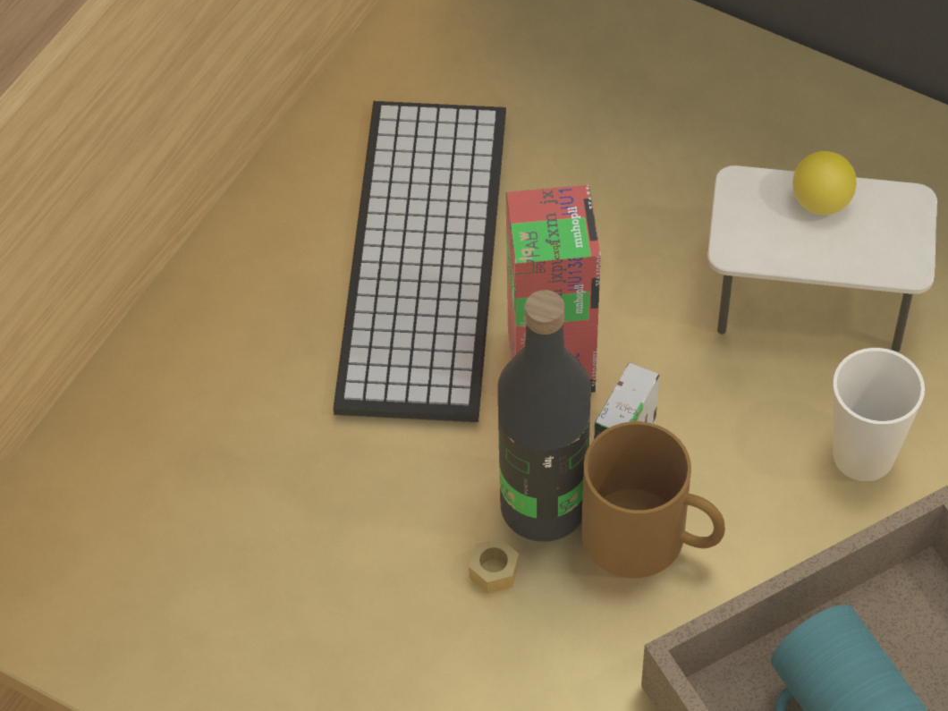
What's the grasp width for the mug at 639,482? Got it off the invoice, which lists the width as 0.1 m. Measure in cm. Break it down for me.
Physical span = 10.0 cm (from the question)
So the width is 10.0 cm.
